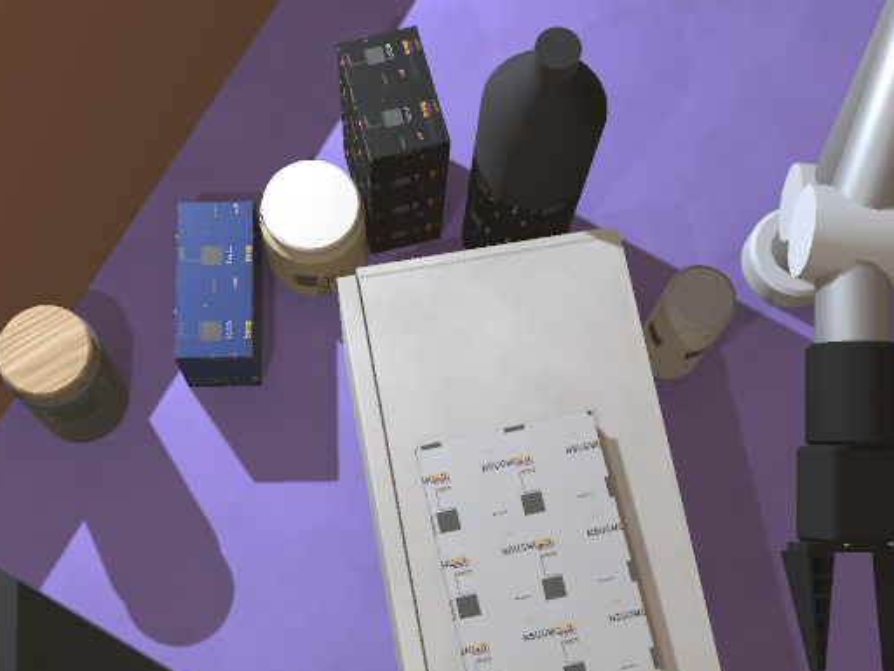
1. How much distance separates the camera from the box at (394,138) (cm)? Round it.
Close to 99cm.
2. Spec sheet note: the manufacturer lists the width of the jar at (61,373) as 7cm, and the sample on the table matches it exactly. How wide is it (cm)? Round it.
7cm wide.
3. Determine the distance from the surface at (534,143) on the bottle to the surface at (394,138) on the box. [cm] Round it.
It comes to 11cm.
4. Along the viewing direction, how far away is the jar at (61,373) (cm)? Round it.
The depth is 94cm.
